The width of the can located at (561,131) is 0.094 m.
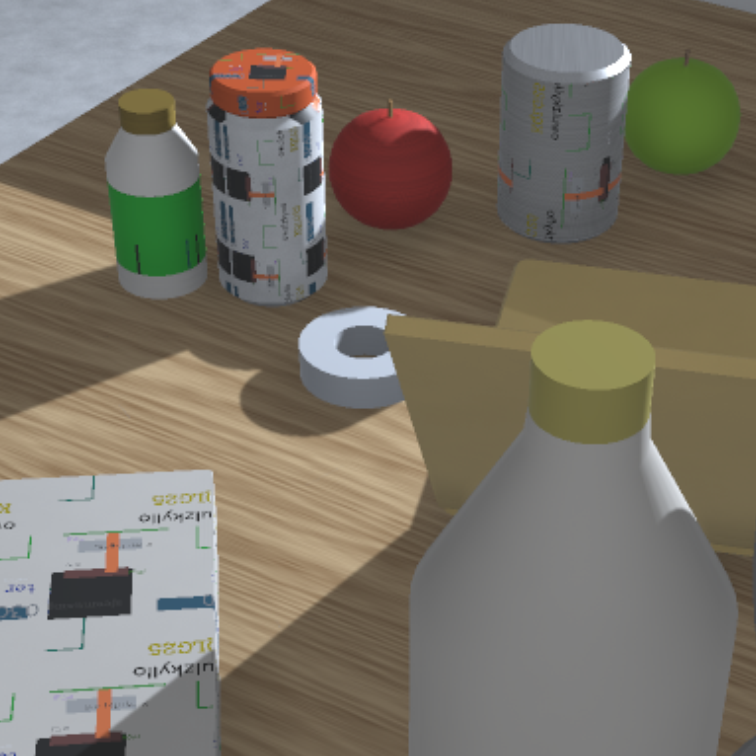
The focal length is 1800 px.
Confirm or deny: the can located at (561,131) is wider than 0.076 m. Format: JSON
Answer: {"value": true}
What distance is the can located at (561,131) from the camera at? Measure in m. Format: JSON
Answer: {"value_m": 1.362}
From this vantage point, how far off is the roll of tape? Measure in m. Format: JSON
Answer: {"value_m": 1.242}
